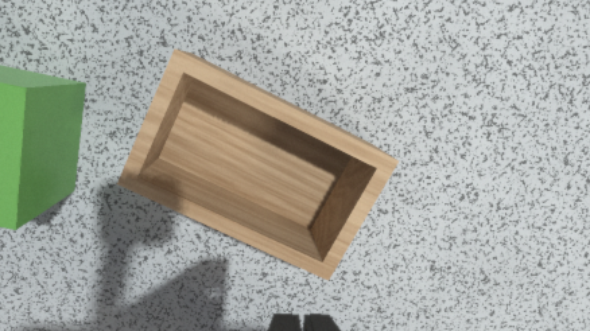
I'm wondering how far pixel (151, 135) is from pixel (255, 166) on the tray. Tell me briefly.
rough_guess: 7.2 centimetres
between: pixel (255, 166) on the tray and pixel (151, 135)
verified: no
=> Looks like 5.8 centimetres.
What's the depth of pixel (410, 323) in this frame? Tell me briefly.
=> Somewhere near 23.2 centimetres.
